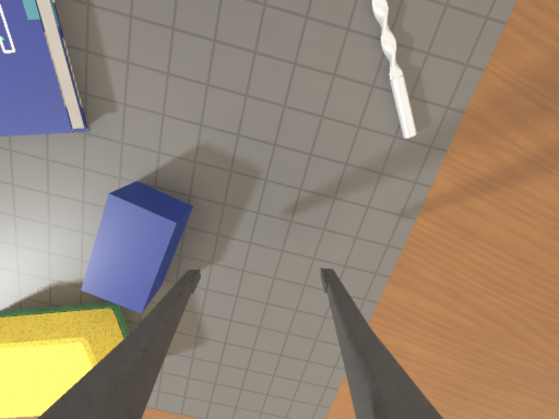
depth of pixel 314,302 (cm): 19.4
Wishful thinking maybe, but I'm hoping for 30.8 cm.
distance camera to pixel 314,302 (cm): 19.4
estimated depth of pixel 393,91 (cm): 14.5
